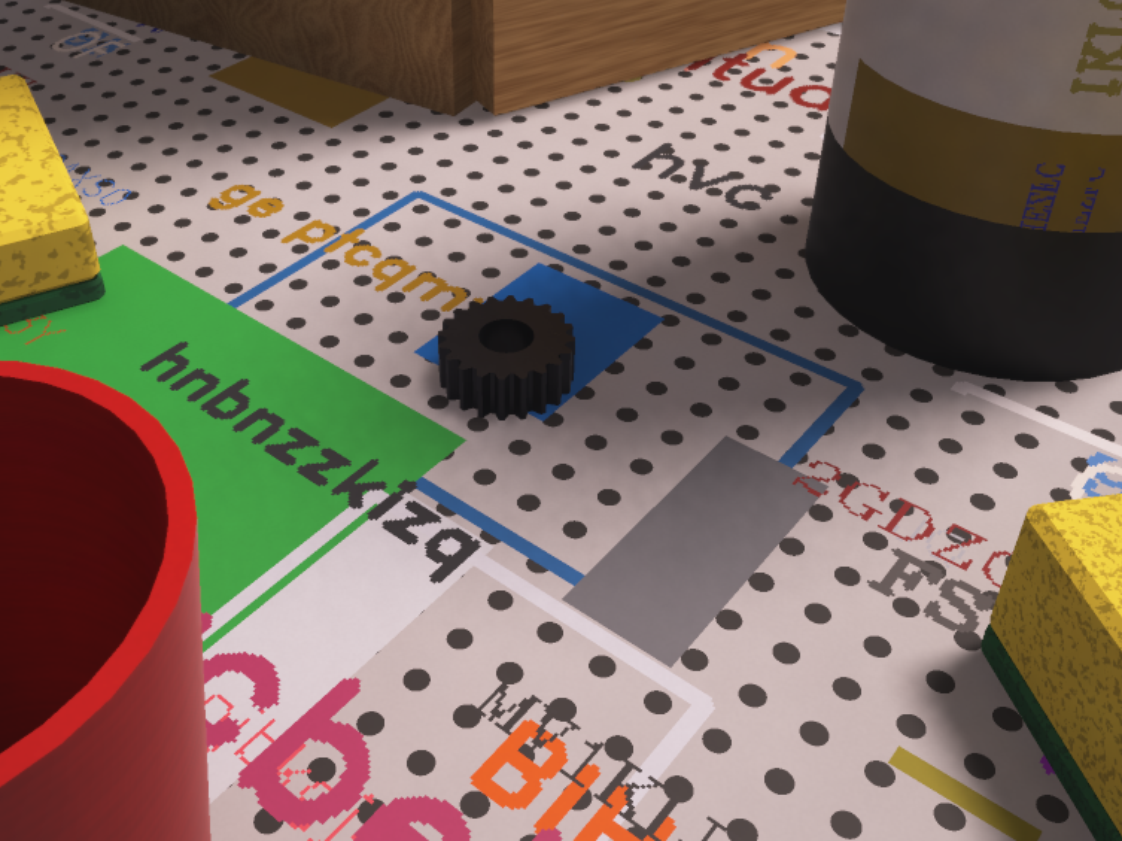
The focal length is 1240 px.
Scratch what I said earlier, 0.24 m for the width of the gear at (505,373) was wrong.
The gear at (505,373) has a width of 0.03 m.
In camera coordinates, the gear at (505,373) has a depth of 0.269 m.
